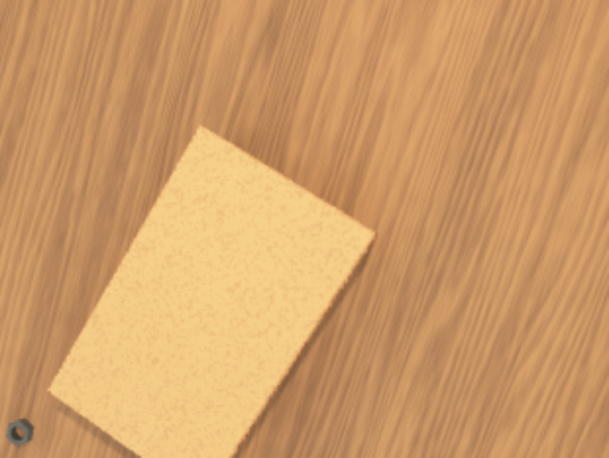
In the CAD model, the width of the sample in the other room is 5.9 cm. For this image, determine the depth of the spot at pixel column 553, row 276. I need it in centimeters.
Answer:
Roughly 27.4 cm.
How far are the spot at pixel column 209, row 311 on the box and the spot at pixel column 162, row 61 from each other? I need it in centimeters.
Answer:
Roughly 10 cm.
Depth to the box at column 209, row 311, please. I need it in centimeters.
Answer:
Roughly 26.1 cm.
